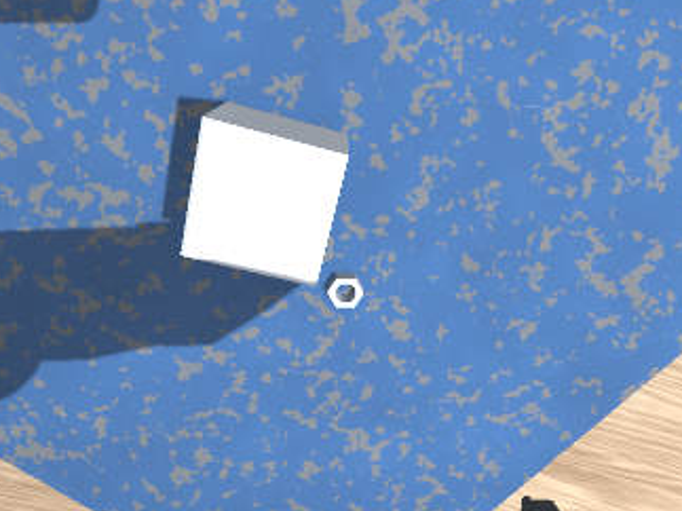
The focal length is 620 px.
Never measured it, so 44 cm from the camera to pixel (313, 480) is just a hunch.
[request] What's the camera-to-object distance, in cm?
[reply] approximately 29.6 cm
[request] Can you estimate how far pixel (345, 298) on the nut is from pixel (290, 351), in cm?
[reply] approximately 3.6 cm
